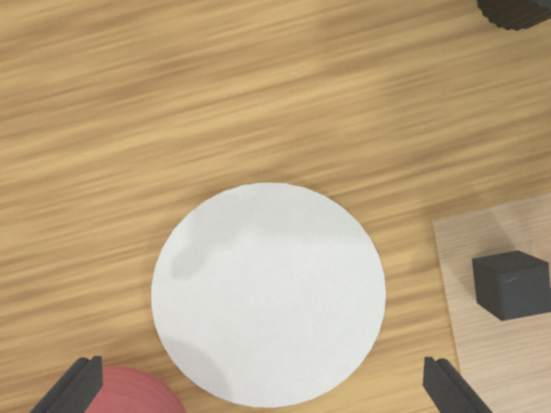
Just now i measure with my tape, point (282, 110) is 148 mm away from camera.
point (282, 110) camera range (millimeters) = 148
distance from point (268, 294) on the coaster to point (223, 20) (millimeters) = 101
